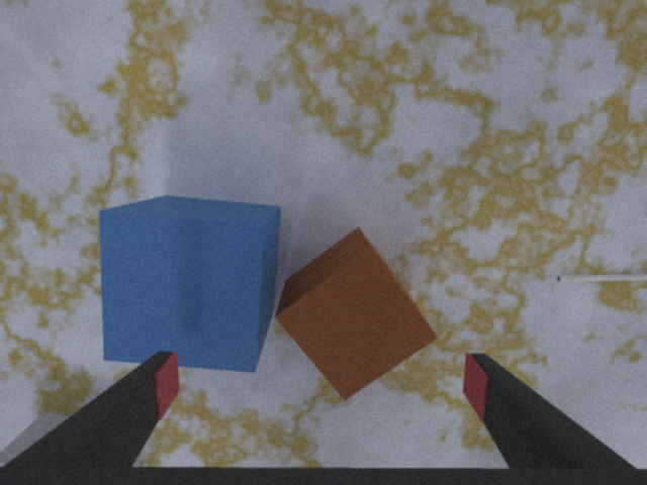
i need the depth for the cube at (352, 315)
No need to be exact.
15 centimetres.

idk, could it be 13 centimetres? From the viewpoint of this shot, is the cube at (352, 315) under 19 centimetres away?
Yes.

